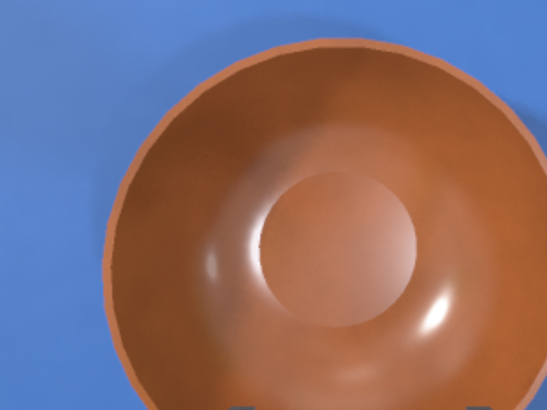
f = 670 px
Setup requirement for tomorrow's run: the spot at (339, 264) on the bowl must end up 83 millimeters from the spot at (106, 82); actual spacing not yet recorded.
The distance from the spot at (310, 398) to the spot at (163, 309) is 74 millimeters.
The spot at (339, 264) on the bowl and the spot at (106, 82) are 126 millimeters apart.
